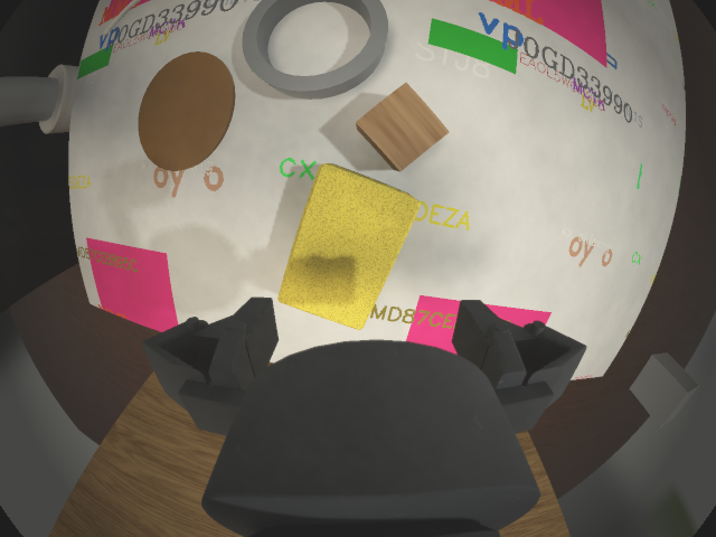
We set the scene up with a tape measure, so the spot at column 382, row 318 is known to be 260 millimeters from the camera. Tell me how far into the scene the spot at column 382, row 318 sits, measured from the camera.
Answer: 260 millimeters.
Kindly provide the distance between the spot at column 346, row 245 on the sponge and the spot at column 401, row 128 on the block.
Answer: Approx. 89 millimeters.
